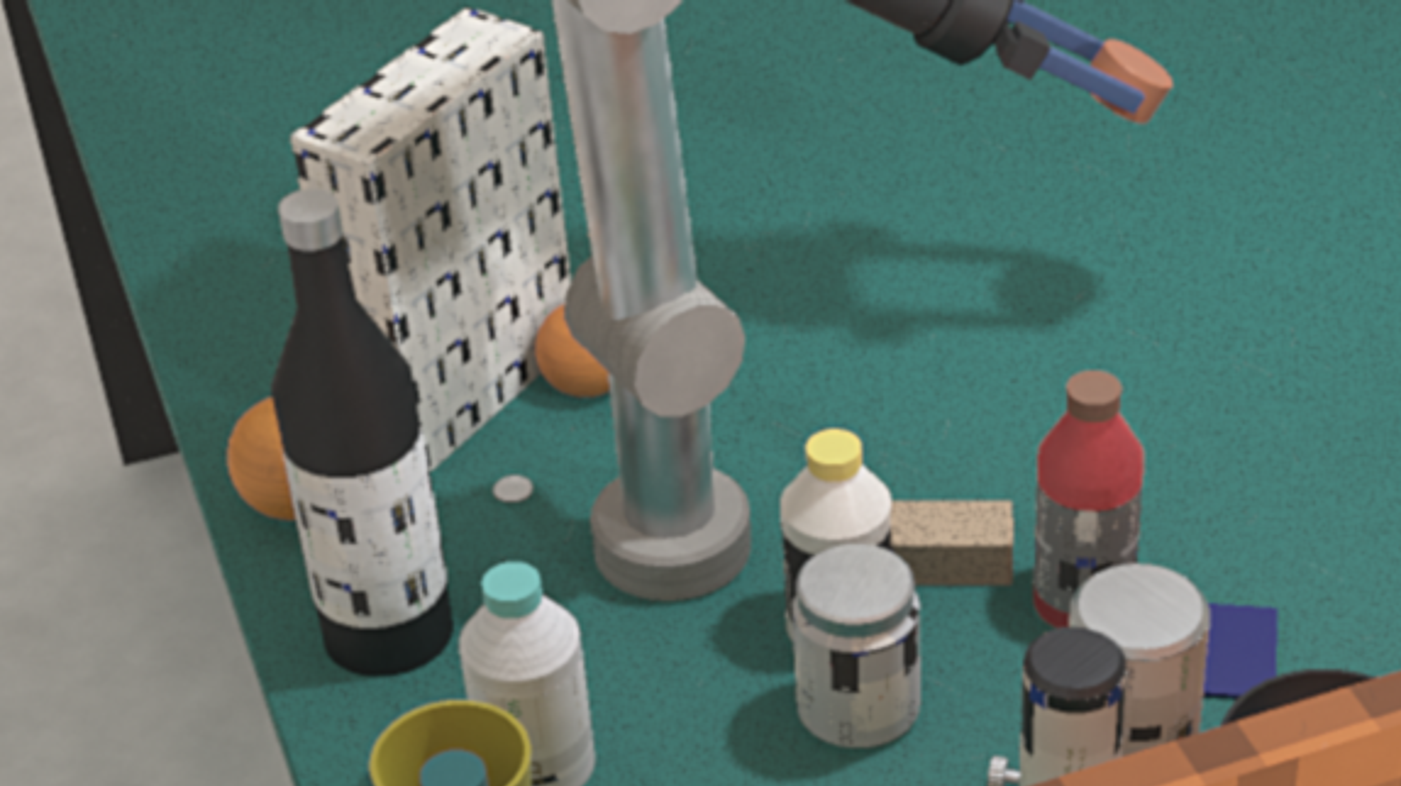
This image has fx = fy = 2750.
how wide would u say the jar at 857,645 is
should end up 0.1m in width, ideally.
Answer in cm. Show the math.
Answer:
Depth: about 149.5 cm
Edge pixels: (796, 645), (918, 645)
Apparent span = 918 - 796 = 122 px
Real span = depth * apparent span / focal length = 149.5 * 122 / 2750 = 6.6 cm
